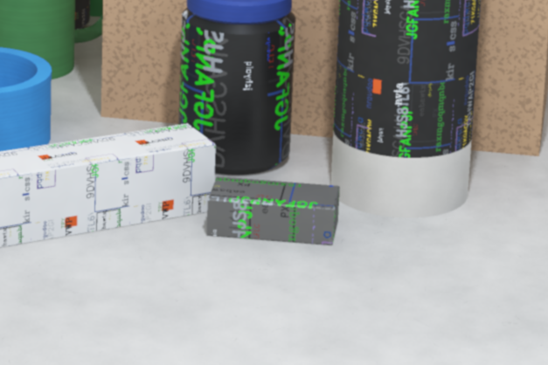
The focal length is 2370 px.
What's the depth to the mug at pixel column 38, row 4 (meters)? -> 1.67 meters, roughly.
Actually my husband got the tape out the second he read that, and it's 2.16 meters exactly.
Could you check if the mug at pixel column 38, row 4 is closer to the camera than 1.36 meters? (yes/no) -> No.
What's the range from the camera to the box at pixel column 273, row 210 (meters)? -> It's 1.84 meters away.
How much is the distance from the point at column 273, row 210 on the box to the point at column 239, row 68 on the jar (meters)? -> Straight line: 0.15 meters.
